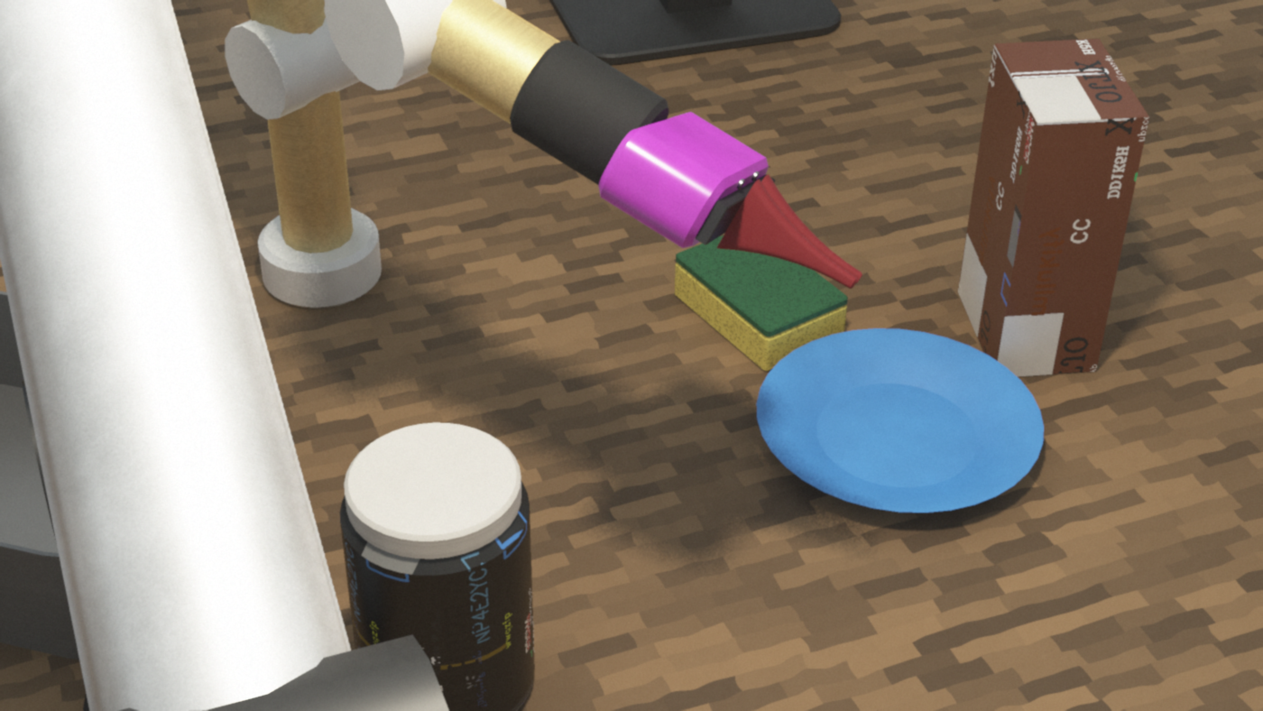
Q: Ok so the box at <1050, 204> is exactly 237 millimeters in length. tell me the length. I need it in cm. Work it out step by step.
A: True span: about 23.7 cm (from the question)
No estimate is needed, so the answer is 23.7 cm.
